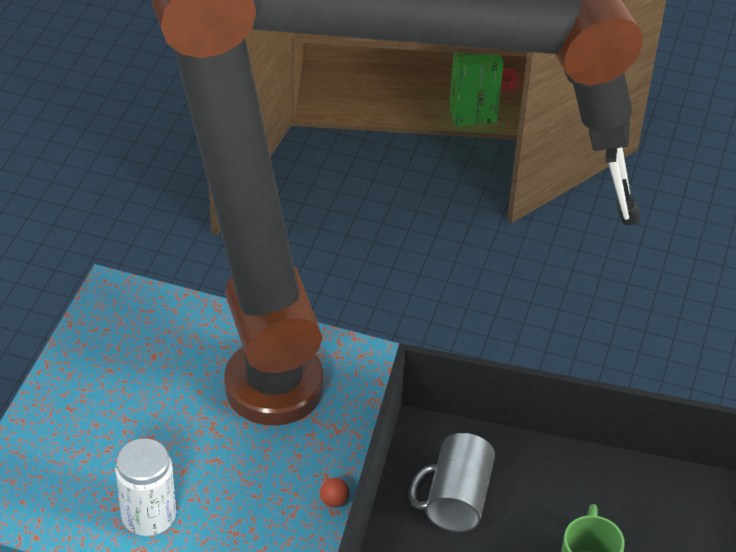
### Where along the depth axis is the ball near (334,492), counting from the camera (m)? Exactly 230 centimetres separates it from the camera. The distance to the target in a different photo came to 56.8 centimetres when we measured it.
2.3

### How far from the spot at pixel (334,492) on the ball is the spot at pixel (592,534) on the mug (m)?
0.34

